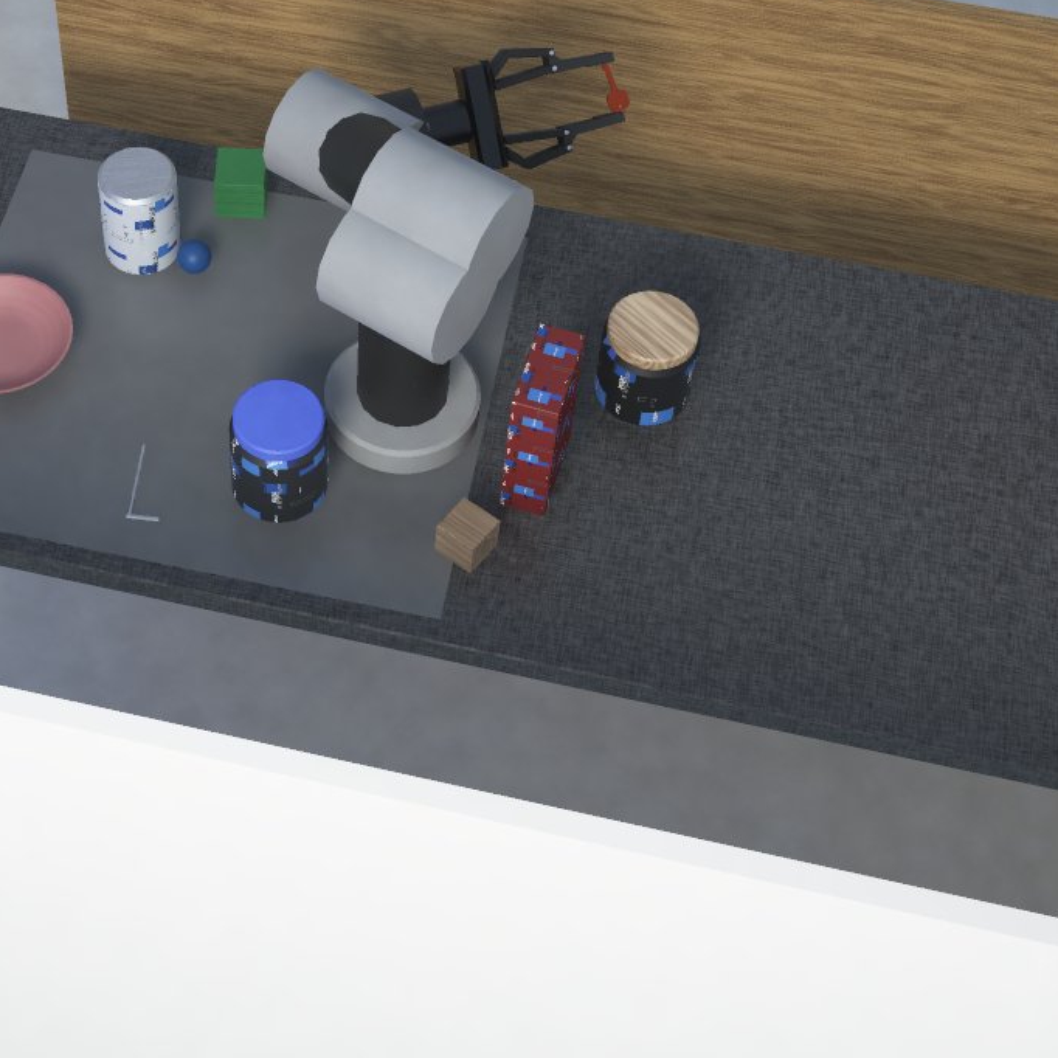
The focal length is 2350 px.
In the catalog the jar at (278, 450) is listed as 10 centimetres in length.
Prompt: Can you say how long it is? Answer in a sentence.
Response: It's 10 centimetres long.

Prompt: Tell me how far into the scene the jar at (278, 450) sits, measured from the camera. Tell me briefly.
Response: 157 centimetres.

